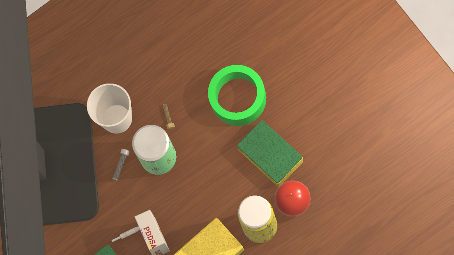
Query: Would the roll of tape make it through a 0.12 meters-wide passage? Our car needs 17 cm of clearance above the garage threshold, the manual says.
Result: Yes
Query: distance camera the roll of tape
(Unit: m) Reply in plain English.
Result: I'd estimate 3.78 meters.
